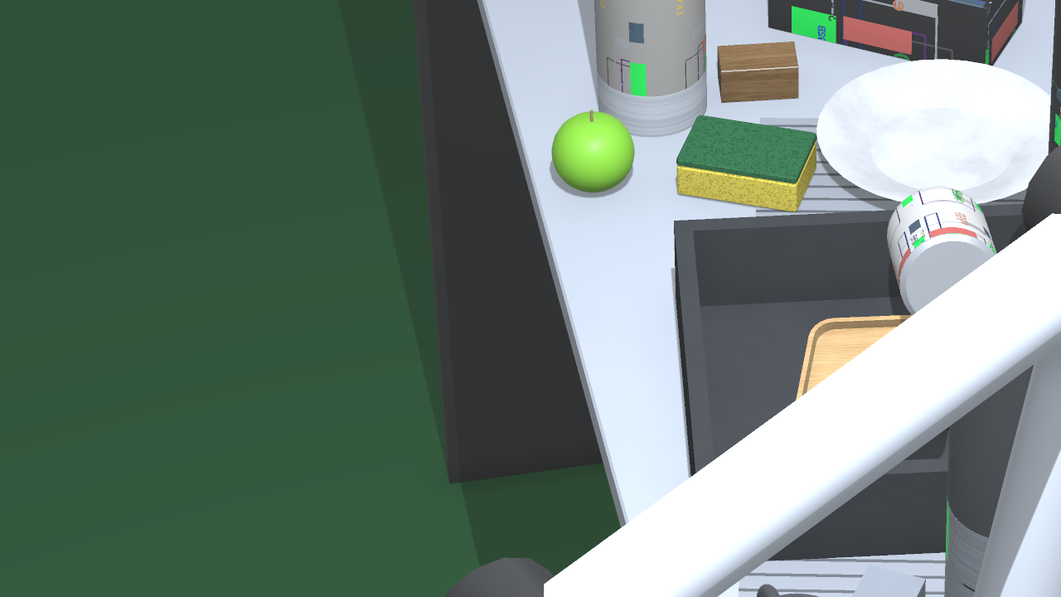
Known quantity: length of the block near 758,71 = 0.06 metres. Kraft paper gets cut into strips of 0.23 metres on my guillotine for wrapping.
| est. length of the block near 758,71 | 0.06 metres |
